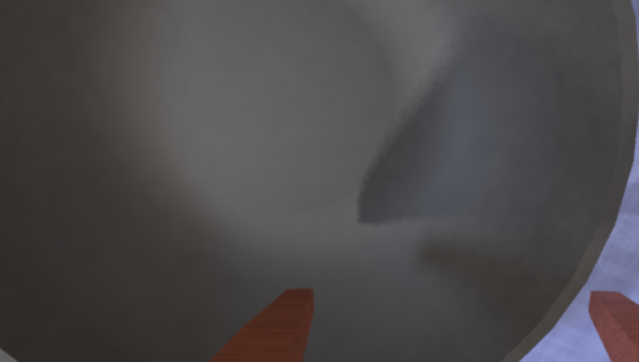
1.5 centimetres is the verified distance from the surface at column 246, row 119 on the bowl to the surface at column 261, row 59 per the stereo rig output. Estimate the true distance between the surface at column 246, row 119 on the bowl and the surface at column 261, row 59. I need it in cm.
1.5
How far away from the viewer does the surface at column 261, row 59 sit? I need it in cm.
12.6
